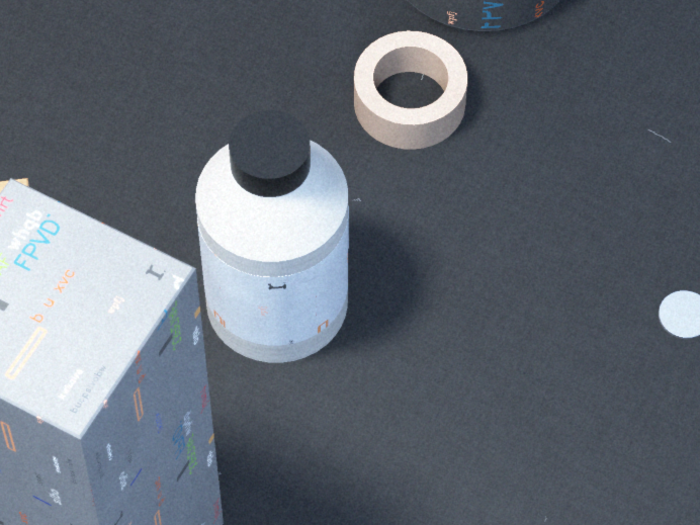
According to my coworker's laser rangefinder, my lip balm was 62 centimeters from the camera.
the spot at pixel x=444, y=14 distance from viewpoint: 103.1 centimeters
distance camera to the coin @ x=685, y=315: 96.7 centimeters
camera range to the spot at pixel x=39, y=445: 74.2 centimeters
